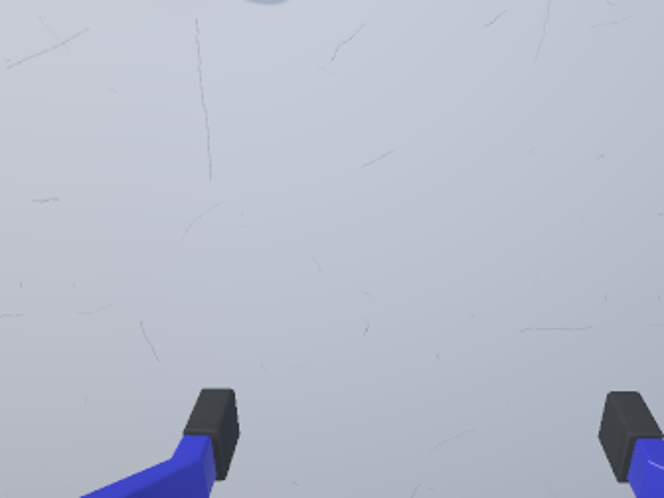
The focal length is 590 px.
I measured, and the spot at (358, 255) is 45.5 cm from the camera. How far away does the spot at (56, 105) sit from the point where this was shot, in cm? 42.7 cm.
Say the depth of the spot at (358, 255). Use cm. 45.5 cm.
